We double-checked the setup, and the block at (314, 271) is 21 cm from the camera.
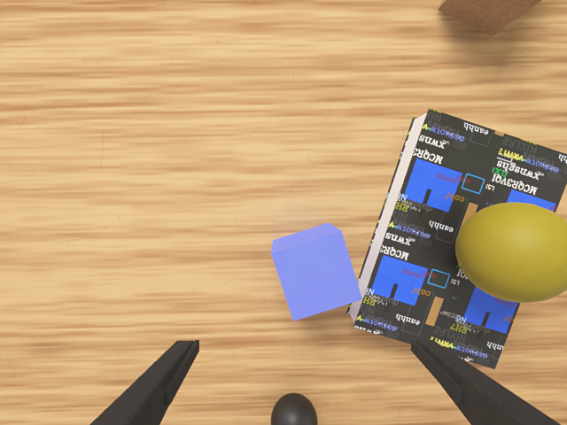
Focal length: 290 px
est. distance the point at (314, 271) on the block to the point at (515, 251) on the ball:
13 cm.
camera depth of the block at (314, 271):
21 cm.
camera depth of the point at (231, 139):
25 cm.
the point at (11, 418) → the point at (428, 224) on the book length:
42 cm.
